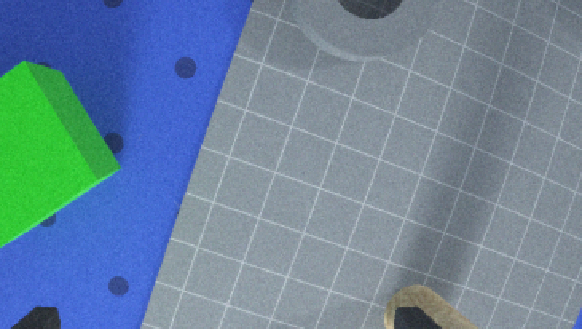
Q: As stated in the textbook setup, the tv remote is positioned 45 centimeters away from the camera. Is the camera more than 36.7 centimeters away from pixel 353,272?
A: No
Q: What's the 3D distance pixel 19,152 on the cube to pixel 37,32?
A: ~7.2 centimeters
